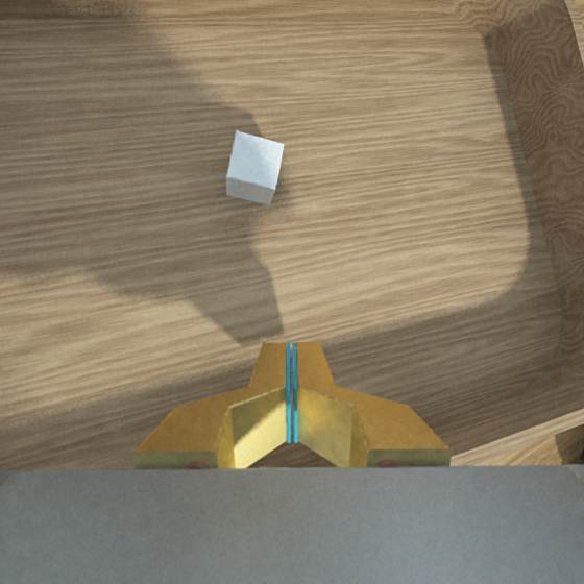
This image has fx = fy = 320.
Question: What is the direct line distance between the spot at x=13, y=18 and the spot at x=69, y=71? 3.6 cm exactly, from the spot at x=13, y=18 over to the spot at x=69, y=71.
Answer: 3.6 cm

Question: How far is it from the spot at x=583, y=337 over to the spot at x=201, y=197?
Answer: About 25.1 cm

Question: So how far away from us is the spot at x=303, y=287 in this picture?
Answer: About 18.6 cm

